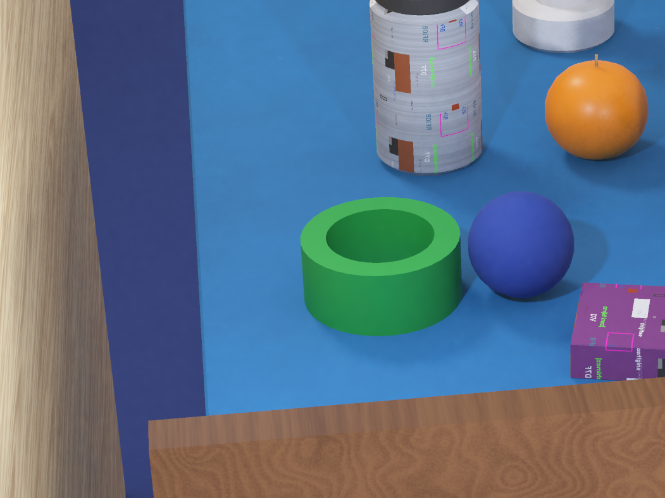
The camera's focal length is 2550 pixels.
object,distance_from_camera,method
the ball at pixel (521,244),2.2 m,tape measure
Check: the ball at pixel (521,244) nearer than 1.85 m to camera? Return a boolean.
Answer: False
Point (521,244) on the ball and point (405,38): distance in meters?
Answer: 0.29 m
